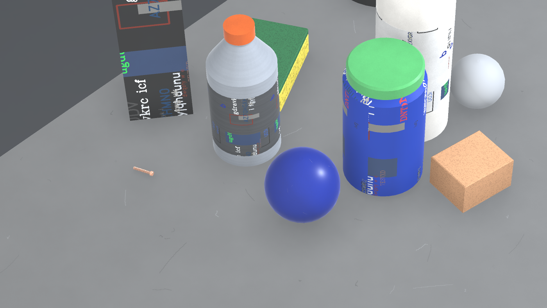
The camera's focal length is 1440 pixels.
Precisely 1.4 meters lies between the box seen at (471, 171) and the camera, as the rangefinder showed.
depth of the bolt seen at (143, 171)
1.46 meters
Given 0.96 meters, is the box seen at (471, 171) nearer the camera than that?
no
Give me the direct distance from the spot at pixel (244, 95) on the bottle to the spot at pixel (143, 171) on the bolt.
0.14 meters
